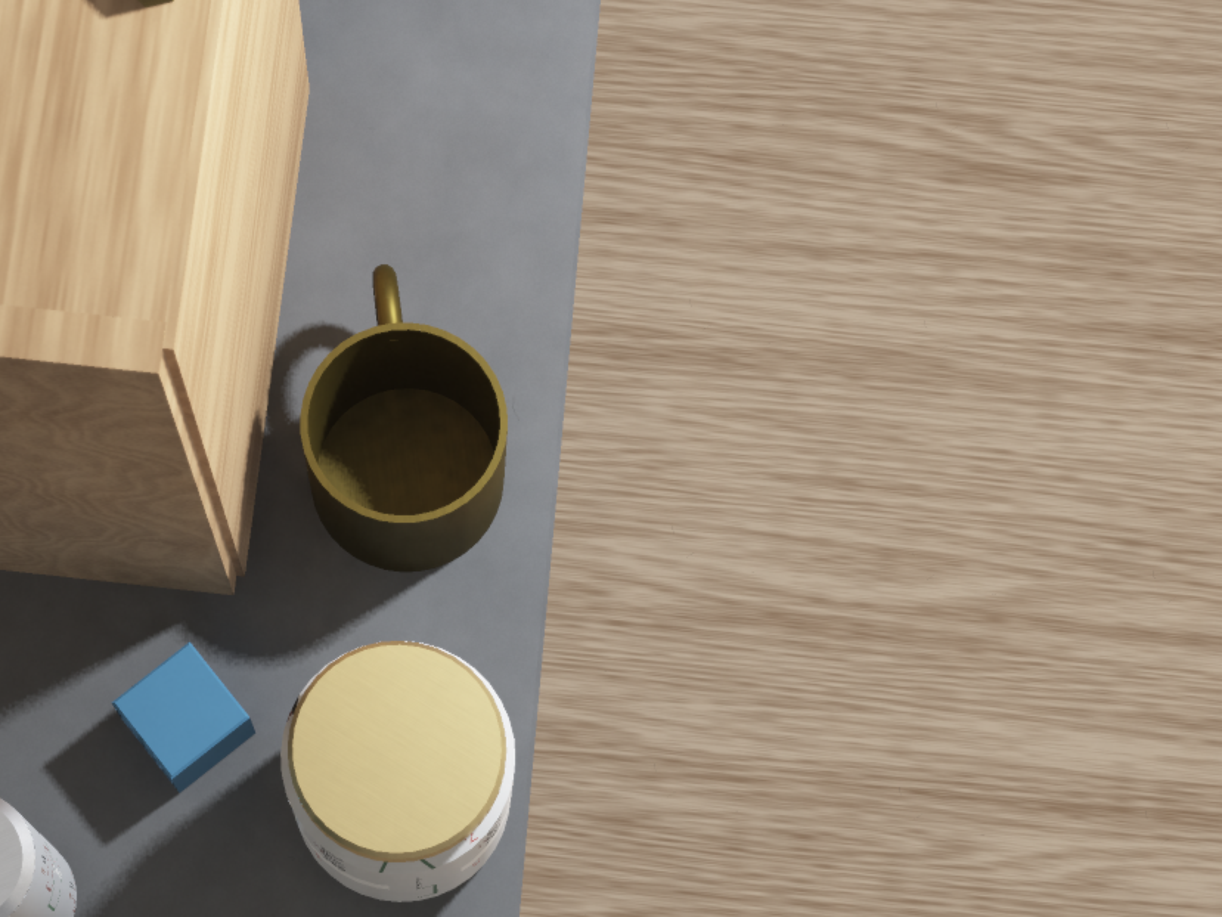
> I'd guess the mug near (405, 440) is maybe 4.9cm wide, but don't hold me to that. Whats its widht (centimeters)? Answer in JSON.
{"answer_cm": 8.9}
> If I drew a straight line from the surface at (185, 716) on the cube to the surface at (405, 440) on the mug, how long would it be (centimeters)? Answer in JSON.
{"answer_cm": 15.7}
